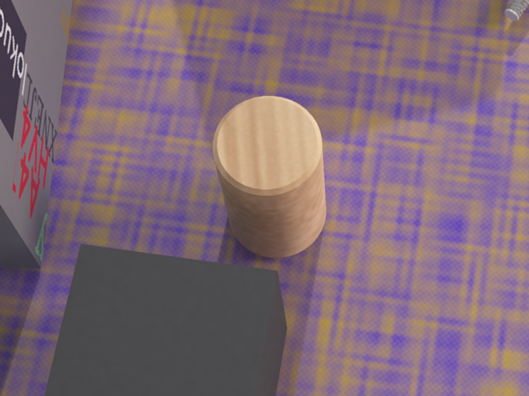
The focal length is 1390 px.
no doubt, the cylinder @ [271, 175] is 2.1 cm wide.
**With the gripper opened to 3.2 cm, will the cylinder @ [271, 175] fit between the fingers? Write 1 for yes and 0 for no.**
1

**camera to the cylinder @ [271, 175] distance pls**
27.6 cm

